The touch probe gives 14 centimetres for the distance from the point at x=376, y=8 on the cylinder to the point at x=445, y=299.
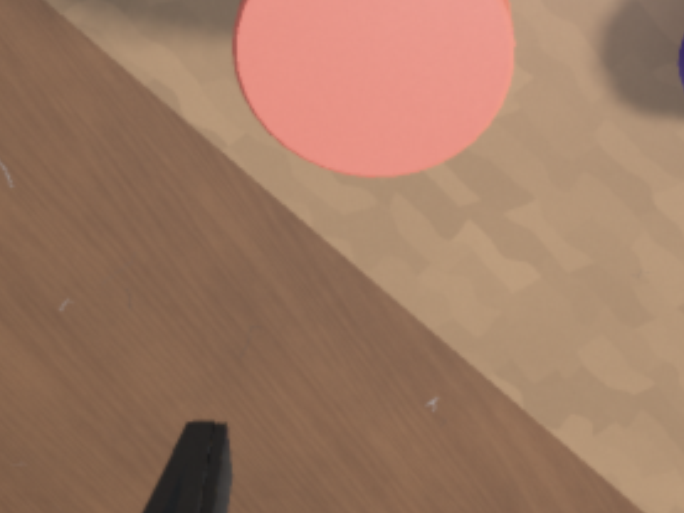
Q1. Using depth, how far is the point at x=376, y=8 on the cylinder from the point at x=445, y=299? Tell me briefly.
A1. From what you told me, 14 centimetres.

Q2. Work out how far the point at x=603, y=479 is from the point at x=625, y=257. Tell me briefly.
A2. 9.1 centimetres

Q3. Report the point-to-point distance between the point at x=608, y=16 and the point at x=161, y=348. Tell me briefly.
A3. 17.3 centimetres

